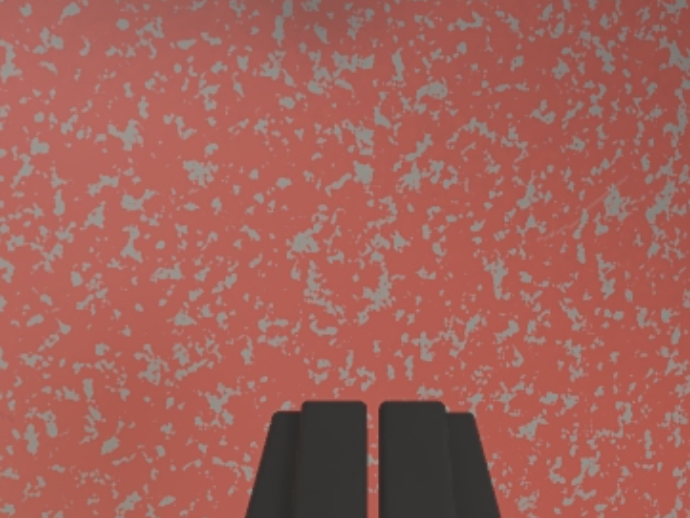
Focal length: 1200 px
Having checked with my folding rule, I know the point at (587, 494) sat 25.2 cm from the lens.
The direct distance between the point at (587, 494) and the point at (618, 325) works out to 3.6 cm.
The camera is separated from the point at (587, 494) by 25.2 cm.
